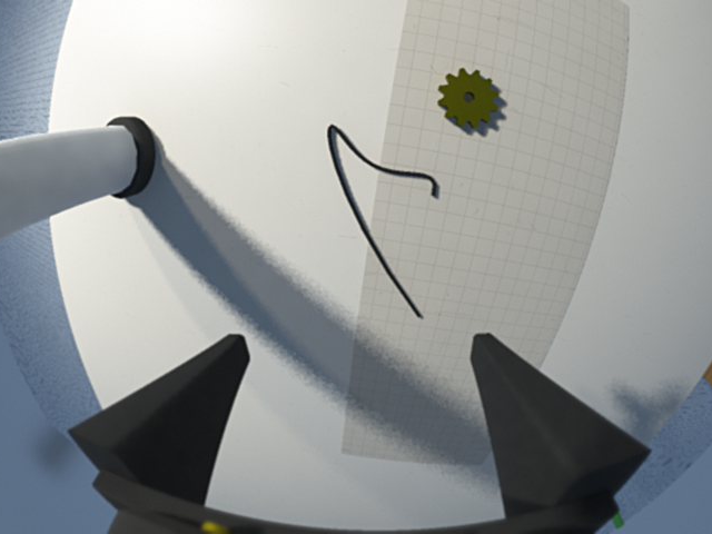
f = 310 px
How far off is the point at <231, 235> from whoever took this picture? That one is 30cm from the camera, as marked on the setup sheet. 30cm, as you mentioned.
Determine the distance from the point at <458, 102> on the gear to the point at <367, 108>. I get 7.5cm.
